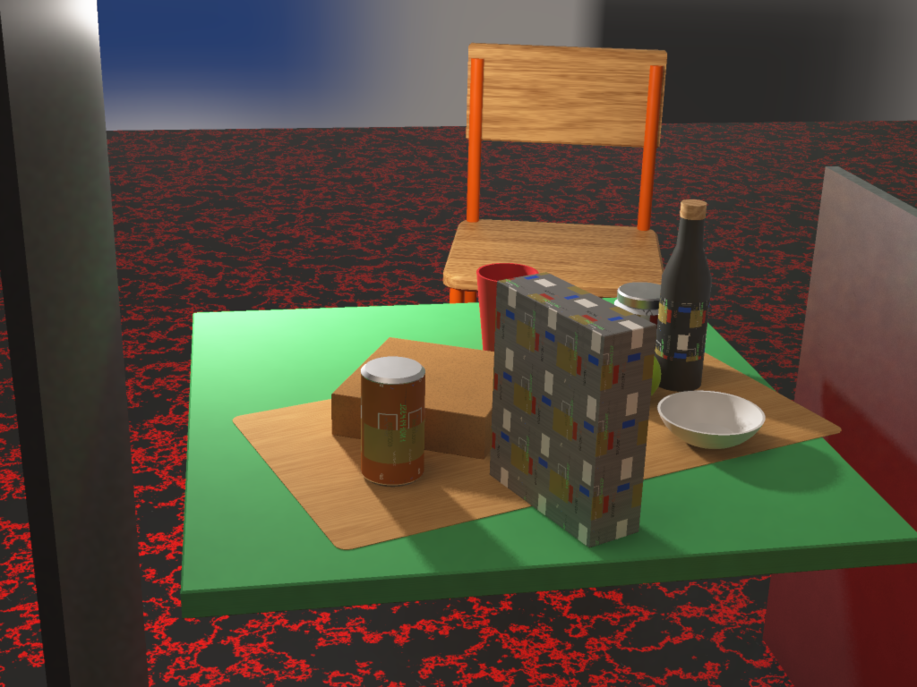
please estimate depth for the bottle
1.53 m
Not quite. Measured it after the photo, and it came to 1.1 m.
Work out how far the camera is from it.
1.1 m
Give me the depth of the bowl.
1.07 m
